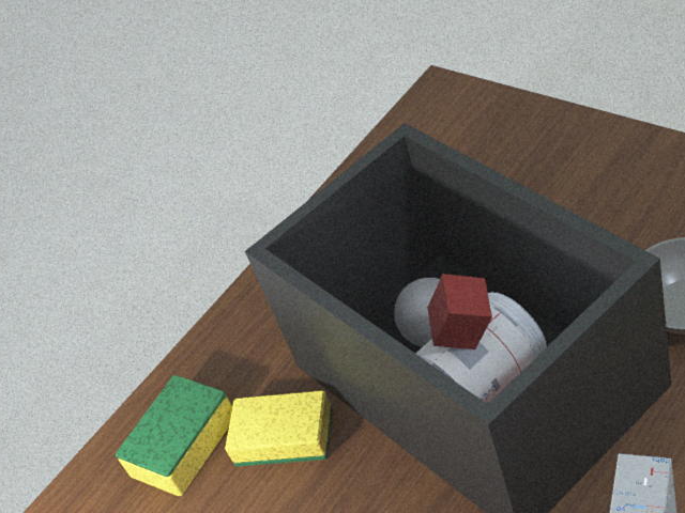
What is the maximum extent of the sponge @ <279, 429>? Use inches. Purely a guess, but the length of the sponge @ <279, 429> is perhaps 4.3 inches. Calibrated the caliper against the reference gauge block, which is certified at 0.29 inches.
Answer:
about 3.7 inches
